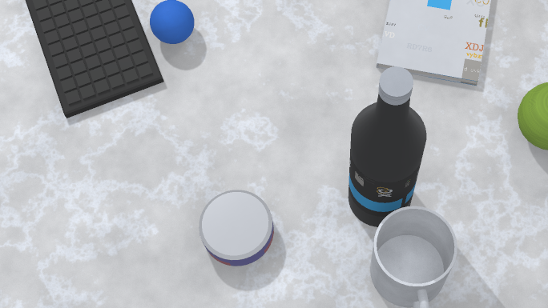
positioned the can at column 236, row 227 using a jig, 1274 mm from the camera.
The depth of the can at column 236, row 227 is 1274 mm.
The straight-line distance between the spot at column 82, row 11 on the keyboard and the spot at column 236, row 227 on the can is 491 mm.
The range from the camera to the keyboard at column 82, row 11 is 1473 mm.
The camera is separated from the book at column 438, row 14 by 1429 mm.
